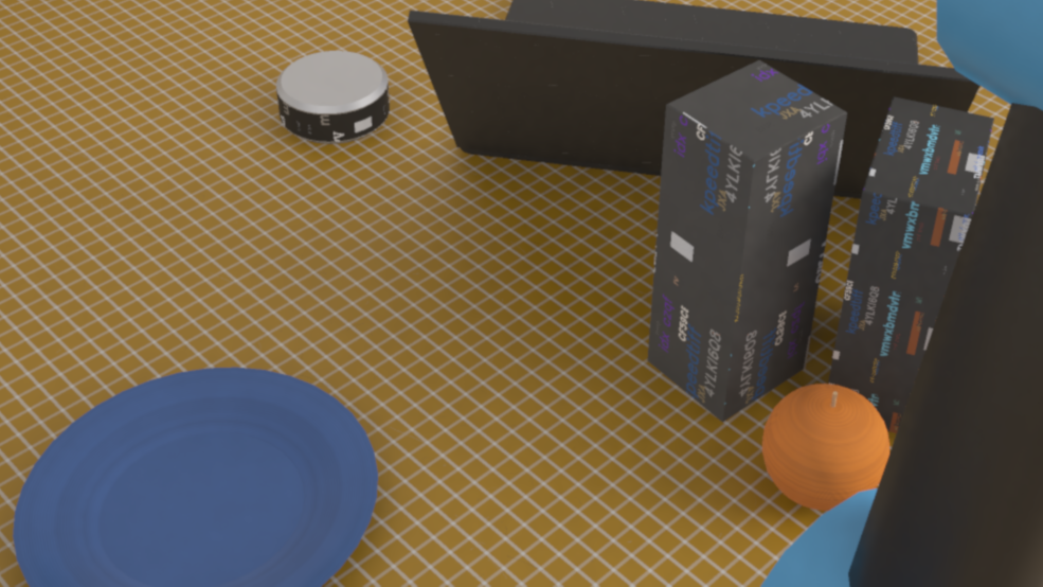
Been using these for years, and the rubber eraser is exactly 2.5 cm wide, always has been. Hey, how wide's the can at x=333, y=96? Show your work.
Distance from the camera ≈ 110.9 cm
Endpoints: (277, 97), (389, 97)
Span in the image = 389 − 277 = 112 px
Focal length ≈ 1460 px
Physical span = distance from the camera × span in the image / focal length = 110.9 × 112 / 1460 = 8.5 cm
